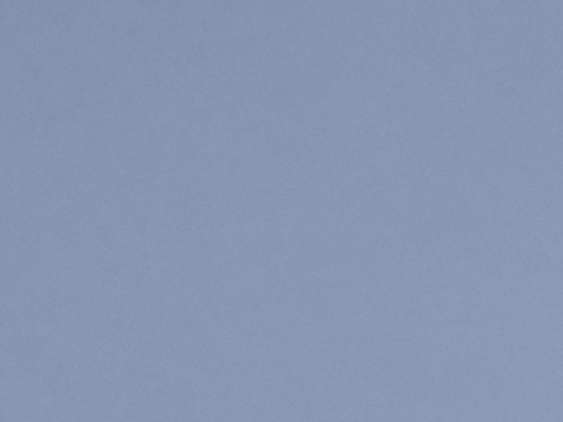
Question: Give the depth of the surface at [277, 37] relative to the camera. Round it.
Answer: 33 cm

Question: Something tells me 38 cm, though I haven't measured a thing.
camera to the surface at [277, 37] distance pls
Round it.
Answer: 33 cm

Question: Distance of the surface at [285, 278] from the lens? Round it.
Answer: 30 cm

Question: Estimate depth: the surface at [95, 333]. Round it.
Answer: 29 cm

